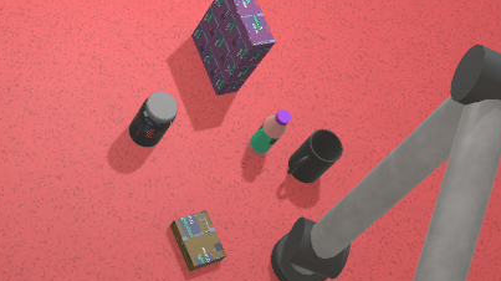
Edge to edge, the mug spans 7 centimeters.
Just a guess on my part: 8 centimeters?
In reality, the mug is 7 centimeters wide.
